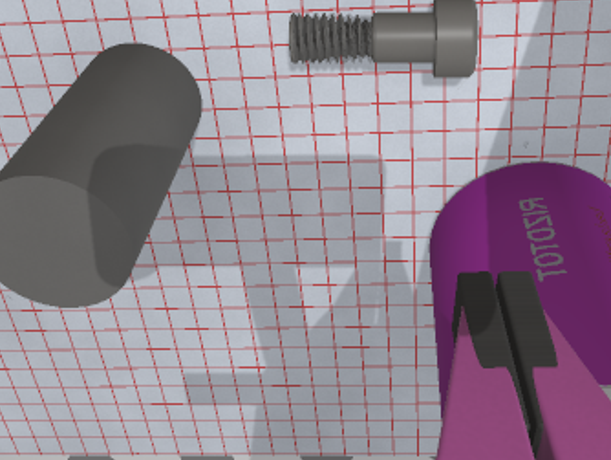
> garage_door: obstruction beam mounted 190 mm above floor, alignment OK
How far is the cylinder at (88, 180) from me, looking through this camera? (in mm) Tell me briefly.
Roughly 188 mm from the viewpoint.
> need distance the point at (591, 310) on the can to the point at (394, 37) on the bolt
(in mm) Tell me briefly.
I'd say 95 mm.
